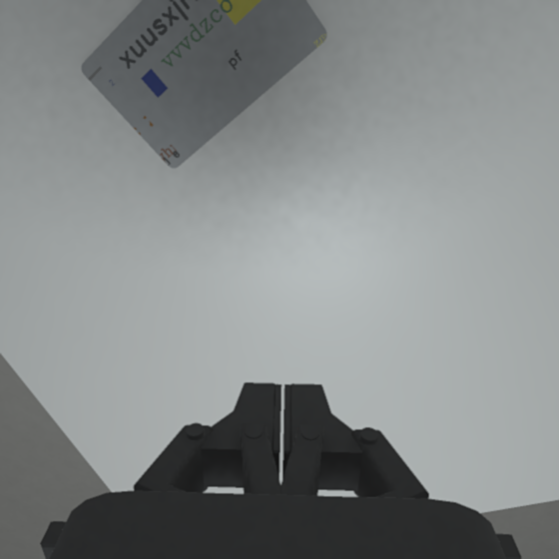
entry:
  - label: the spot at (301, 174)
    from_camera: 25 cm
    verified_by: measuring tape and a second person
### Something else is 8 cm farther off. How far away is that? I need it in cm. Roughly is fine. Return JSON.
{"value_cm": 33}

